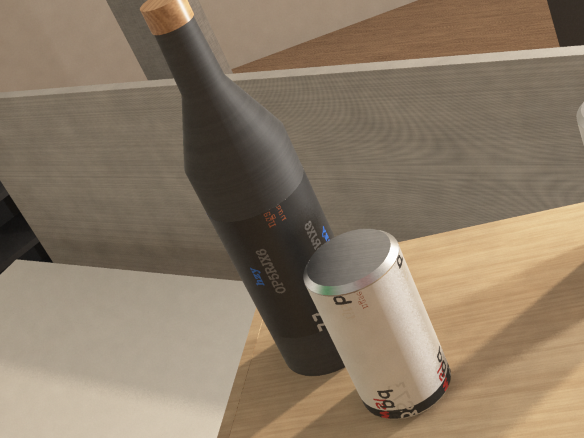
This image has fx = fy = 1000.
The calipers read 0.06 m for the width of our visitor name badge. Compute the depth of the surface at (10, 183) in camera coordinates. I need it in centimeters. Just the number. 190.4
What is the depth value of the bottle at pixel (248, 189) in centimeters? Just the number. 67.1
